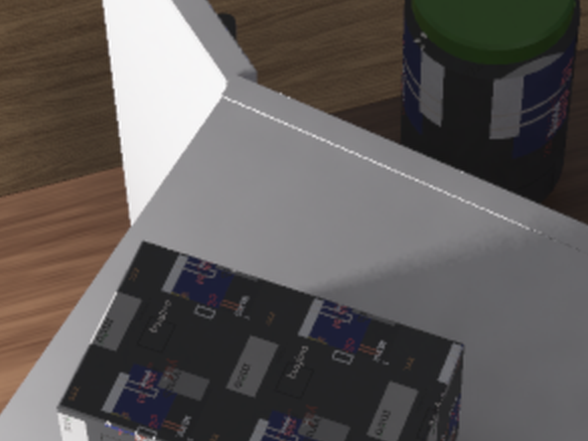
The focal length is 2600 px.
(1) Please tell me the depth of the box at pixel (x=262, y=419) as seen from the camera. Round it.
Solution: Close to 87 cm.
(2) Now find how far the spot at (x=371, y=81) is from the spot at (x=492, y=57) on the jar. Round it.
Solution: It comes to 134 cm.
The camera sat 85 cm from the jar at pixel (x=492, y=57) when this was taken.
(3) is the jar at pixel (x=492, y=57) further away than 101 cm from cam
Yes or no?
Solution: no
